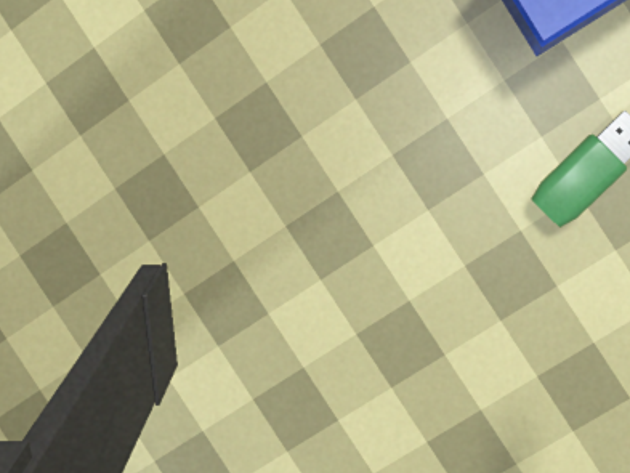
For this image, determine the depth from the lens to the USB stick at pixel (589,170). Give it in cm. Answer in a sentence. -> Along the camera's viewing axis, the USB stick at pixel (589,170) is 24.4 centimetres out.
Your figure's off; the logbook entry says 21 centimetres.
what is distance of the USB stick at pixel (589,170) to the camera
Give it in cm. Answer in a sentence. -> In camera coordinates, the USB stick at pixel (589,170) has a depth of 21 centimetres.
